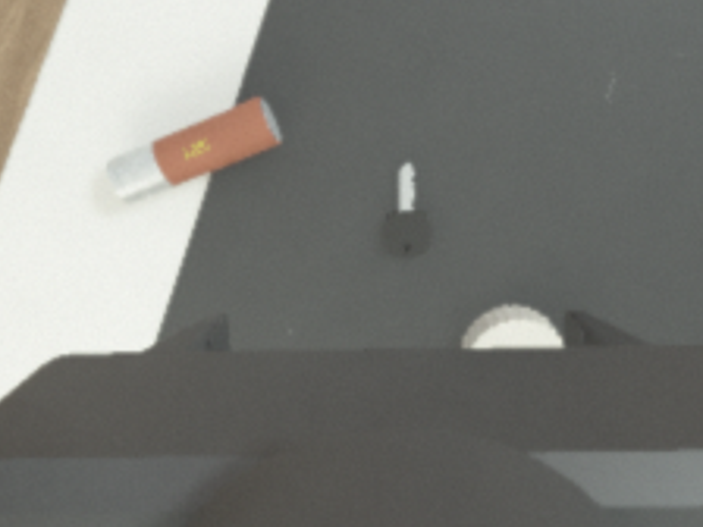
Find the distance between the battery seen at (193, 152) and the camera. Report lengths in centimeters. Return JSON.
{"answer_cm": 27.5}
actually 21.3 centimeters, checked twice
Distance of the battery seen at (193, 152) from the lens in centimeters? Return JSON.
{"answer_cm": 21.3}
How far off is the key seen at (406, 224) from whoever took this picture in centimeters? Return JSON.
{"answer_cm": 23.2}
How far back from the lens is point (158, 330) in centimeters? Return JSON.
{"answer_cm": 25.1}
